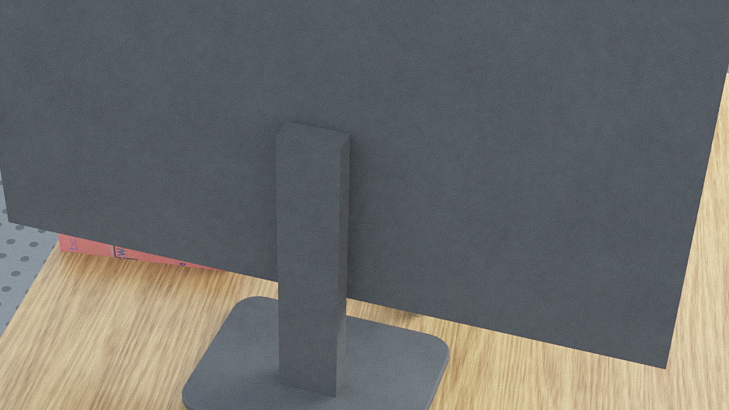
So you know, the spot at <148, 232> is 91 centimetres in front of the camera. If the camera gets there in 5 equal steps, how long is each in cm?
18.2
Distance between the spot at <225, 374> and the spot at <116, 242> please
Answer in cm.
11.6
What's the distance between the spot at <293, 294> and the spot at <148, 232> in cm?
11.1
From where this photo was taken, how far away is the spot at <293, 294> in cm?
87.4
